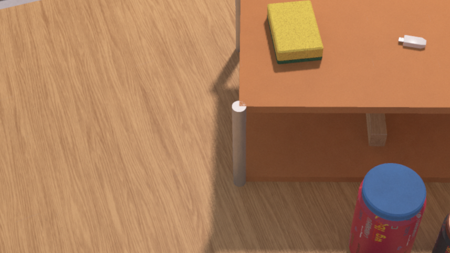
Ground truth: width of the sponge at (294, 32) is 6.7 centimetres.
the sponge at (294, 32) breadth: 6.7 centimetres.
